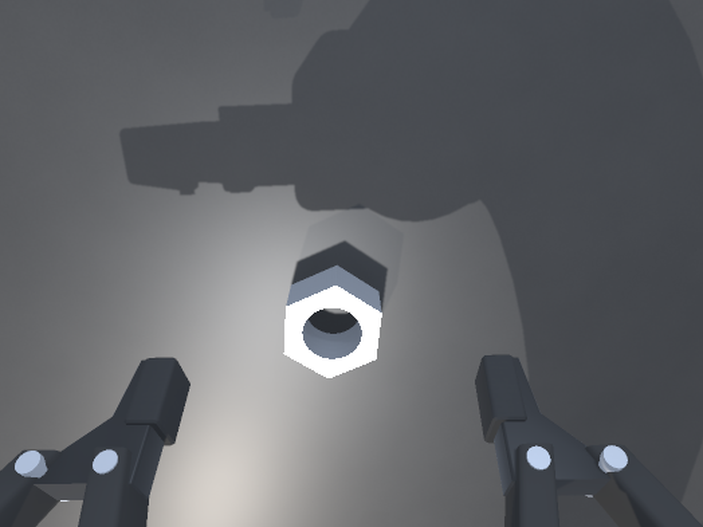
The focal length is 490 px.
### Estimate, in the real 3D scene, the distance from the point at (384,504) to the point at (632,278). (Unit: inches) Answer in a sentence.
I get 5.7 inches.

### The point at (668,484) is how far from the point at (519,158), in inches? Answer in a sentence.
I'd say 7 inches.

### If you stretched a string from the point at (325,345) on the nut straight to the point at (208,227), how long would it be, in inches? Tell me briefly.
About 2.3 inches.

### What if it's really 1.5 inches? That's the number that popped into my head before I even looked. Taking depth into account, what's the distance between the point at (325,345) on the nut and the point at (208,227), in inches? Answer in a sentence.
They're about 2.3 inches apart.

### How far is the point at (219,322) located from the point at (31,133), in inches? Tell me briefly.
Approximately 3.3 inches.

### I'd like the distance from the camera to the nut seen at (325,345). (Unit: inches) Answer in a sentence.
That's 7.1 inches.

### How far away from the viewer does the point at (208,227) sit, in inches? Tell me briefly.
Looks like 6.7 inches.

